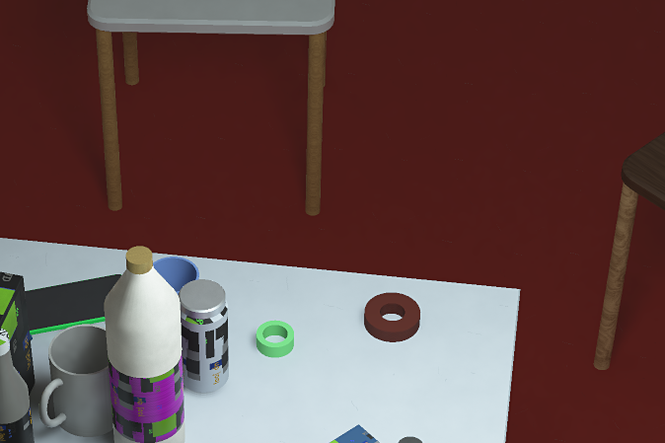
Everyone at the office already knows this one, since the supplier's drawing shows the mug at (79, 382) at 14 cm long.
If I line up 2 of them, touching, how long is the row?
That comes to 28 cm.

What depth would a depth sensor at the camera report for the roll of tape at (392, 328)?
That's 287 cm.

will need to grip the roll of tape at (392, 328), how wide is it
7 cm wide.

